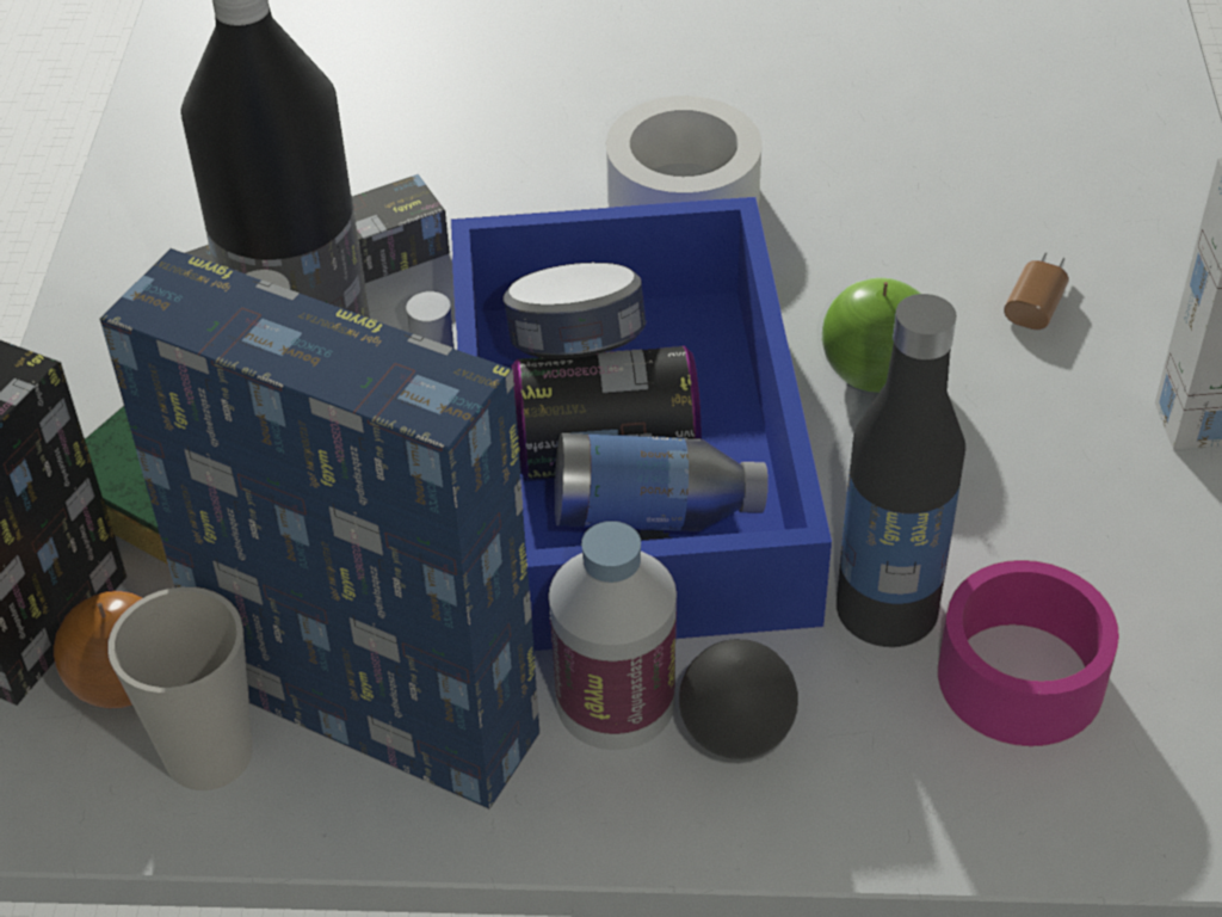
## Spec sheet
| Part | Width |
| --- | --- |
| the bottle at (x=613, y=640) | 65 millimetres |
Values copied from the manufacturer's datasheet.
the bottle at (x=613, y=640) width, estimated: 65 millimetres
